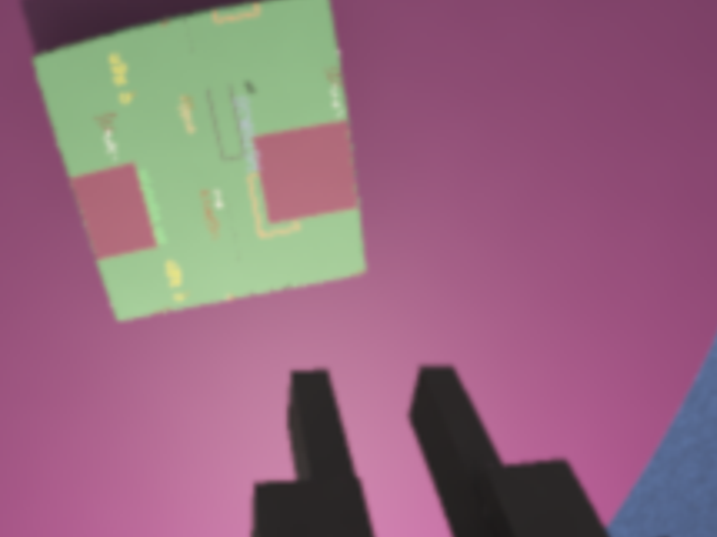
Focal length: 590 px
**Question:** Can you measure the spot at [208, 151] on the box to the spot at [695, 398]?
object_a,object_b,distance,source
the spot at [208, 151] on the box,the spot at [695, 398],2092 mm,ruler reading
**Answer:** 2092 mm

